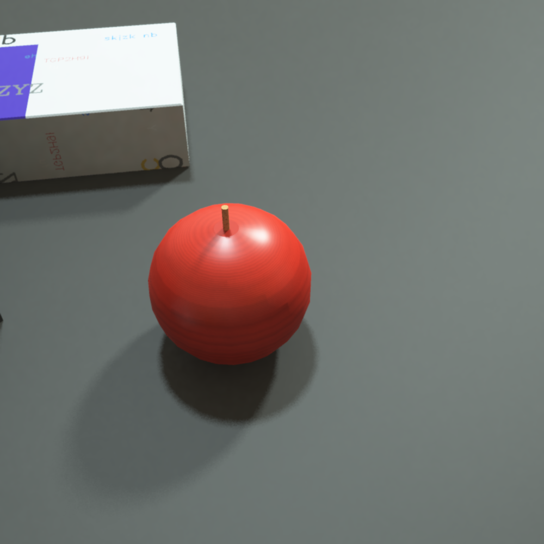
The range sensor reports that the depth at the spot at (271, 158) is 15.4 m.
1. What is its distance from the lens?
It looks closer to 15.4 inches, so I'd double-check that 15.4 m.
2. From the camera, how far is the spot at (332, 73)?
17.8 inches
